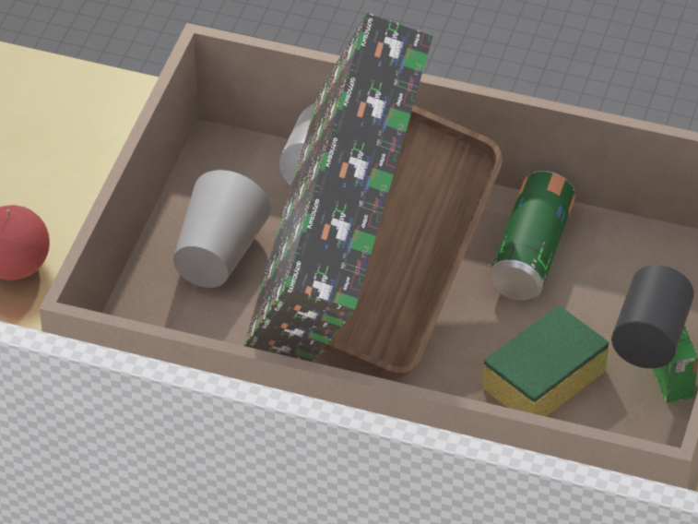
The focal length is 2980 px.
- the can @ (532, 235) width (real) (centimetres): 5
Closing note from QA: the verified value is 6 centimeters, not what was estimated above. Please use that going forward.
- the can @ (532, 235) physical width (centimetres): 6
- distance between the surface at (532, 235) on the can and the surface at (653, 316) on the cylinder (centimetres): 23
